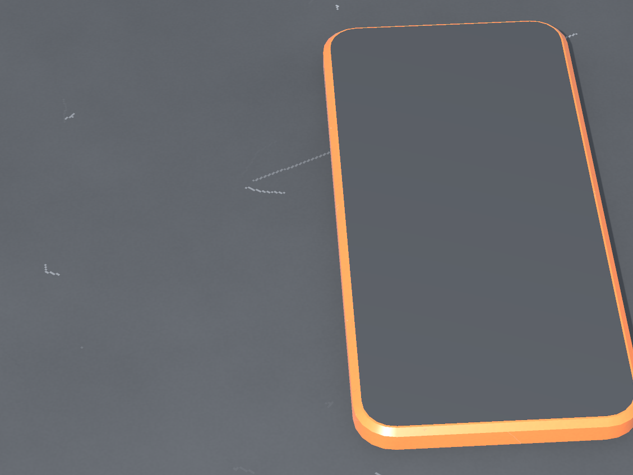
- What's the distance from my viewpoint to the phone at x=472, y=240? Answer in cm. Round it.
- 47 cm
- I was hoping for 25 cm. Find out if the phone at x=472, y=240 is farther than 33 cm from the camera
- yep
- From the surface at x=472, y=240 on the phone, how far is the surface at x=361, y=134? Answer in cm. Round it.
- 5 cm
